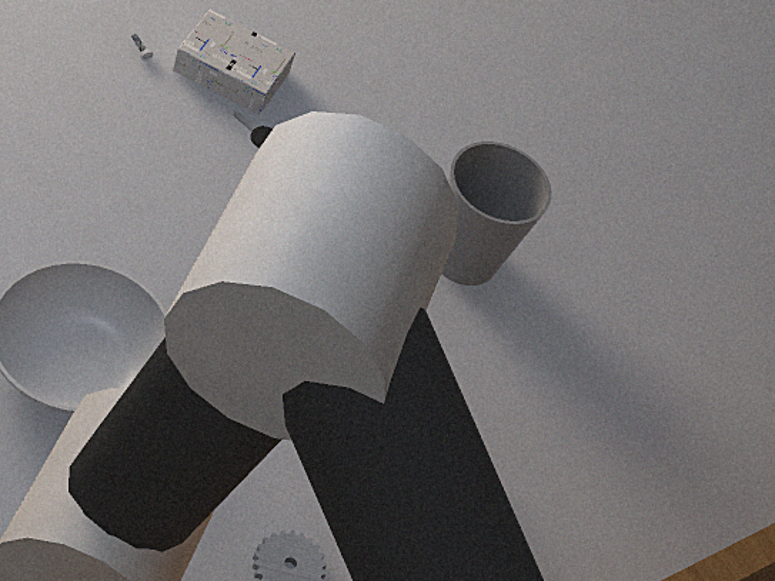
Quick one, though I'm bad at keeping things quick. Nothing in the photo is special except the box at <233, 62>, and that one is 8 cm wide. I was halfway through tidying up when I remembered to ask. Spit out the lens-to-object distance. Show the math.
True span ≈ 8.0 cm, as given
Edge pixels: (187, 37), (280, 85)
Span in the image = √((280 − 187)² + (85 − 37)²) = 105 px
Focal length ≈ 1600 px
Depth = focal length × true span / span in the image = 1600 × 8.0 / 105 = 121.9 cm
